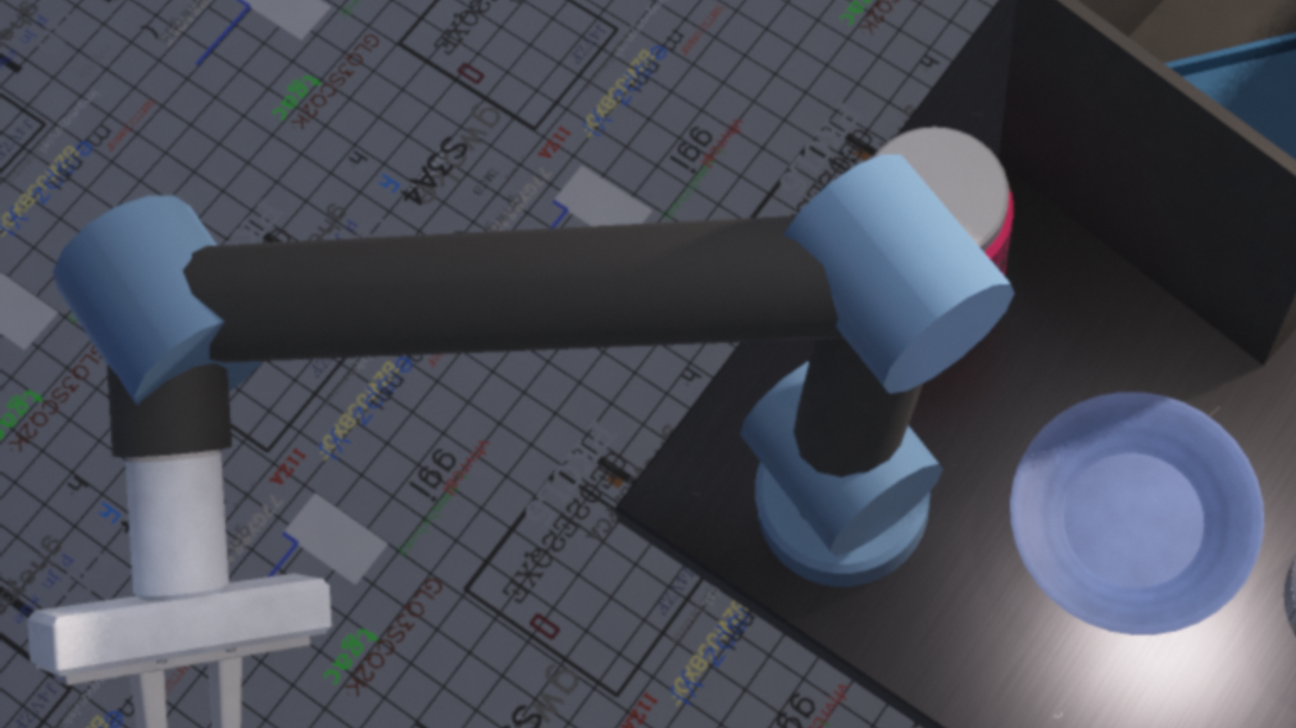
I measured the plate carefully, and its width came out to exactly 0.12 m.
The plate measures 0.12 m across.
